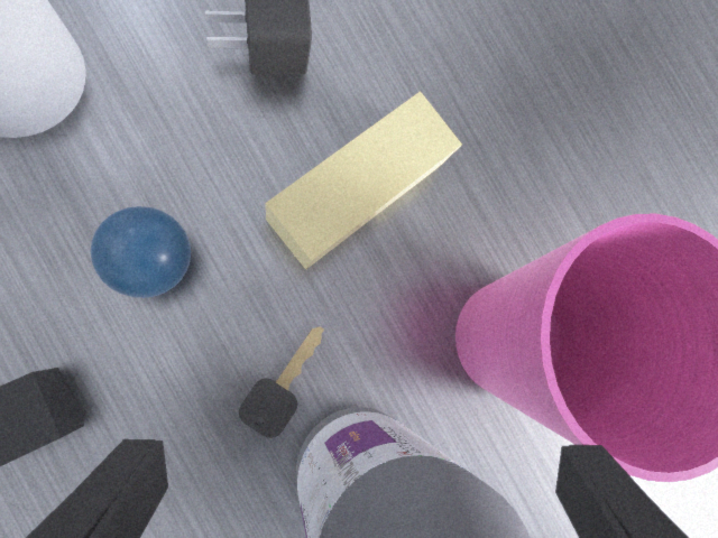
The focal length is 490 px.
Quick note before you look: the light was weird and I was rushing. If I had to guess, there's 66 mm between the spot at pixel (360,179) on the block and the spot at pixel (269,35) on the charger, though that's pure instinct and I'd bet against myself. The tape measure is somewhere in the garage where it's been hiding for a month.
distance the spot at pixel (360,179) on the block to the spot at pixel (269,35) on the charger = 77 mm
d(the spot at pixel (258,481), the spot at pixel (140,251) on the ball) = 119 mm
